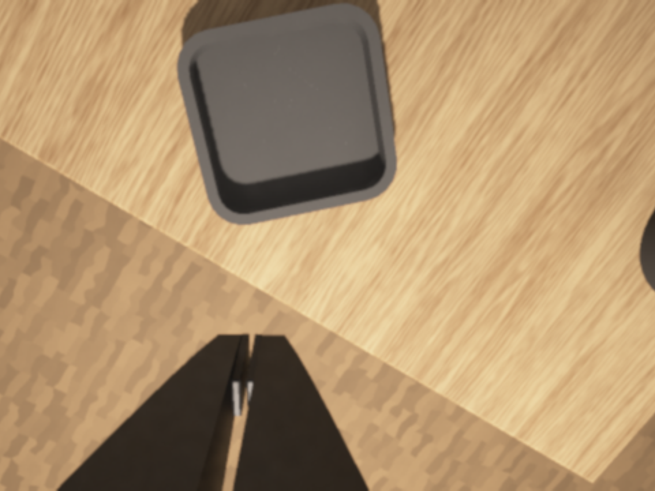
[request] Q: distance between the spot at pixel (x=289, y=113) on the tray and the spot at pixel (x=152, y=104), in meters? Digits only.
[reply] 0.079
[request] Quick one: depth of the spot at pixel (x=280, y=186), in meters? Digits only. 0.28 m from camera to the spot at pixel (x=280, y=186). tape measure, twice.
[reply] 0.28
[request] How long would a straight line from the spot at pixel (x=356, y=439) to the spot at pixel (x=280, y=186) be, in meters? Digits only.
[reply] 0.949
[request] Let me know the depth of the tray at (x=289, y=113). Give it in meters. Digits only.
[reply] 0.271
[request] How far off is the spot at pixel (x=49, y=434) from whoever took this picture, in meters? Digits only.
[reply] 0.995
